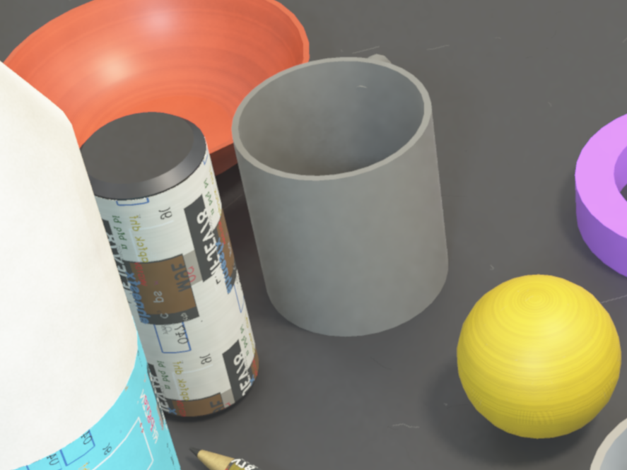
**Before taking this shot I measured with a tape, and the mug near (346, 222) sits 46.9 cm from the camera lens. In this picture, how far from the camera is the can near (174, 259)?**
about 43.6 cm

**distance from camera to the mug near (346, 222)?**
46.9 cm

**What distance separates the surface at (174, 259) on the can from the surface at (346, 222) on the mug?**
about 6.3 cm

